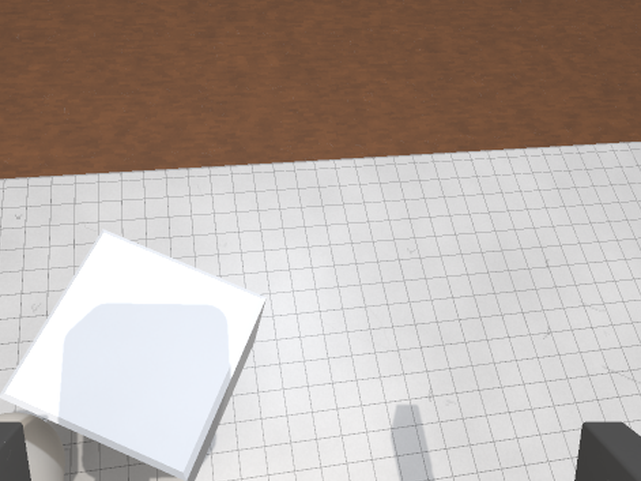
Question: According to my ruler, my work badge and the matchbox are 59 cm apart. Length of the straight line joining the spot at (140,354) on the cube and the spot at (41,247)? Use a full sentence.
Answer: The straight-line distance between the spot at (140,354) on the cube and the spot at (41,247) is 8.3 cm.

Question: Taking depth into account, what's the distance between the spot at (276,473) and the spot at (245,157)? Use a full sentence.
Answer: The segment joining the spot at (276,473) and the spot at (245,157) has a length of 114.2 cm.

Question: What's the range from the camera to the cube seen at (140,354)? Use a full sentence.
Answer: The scene depth at the cube seen at (140,354) is 12.5 cm.

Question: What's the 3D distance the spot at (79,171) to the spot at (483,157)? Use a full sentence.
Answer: In the real scene, the spot at (79,171) and the spot at (483,157) are separated by 112.6 cm, point to point.

